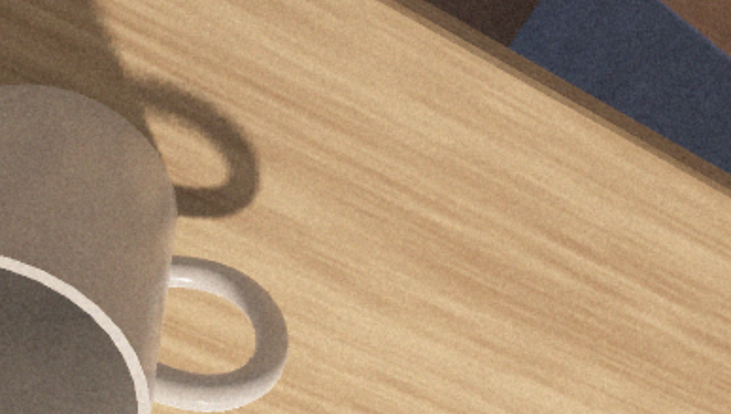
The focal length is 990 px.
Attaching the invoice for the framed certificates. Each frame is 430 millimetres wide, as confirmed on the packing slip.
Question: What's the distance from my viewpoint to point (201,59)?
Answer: 303 millimetres.

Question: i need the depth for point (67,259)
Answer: 227 millimetres.

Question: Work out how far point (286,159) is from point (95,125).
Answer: 62 millimetres.

